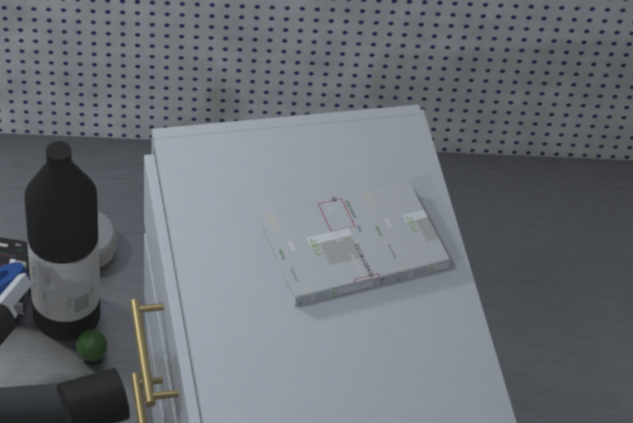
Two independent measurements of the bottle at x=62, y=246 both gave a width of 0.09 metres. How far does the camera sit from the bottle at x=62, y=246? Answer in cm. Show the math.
Actual size = 9.0 cm (as stated)
Edges: (27, 241), (98, 239)
Size in pixels = √((98 - 27)² + (241 - 239)²) = 71 px
Focal length ≈ 1920 px
Depth = focal length × actual size / size in pixels = 1920 × 9.0 / 71 = 243.4 cm
